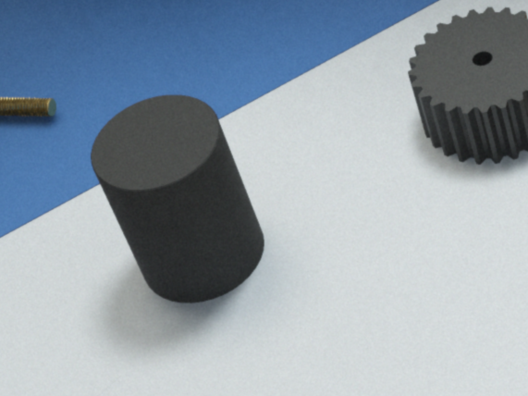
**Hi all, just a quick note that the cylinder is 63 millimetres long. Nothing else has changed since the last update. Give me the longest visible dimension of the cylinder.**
63 millimetres

